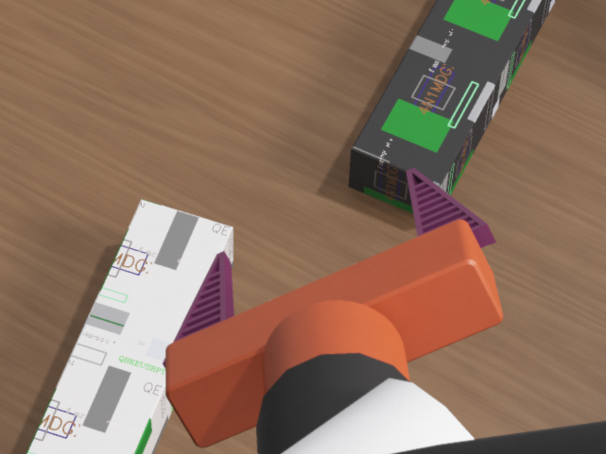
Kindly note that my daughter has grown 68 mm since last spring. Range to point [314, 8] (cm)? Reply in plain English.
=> It's 120.9 centimetres away.
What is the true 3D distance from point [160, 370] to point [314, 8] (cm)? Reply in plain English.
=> They're about 24.4 centimetres apart.
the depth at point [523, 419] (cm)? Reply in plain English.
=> 108.9 centimetres from the camera.
